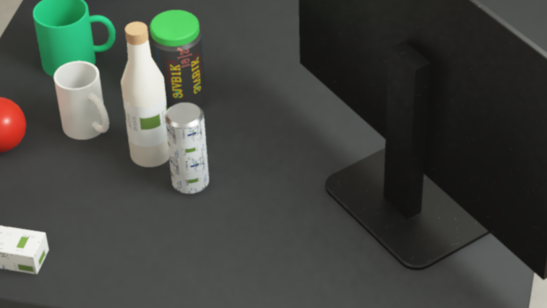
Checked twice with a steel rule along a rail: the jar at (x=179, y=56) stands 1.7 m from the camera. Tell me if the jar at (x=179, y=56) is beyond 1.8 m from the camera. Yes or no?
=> No
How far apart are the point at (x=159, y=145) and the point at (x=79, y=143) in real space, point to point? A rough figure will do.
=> 0.1 m
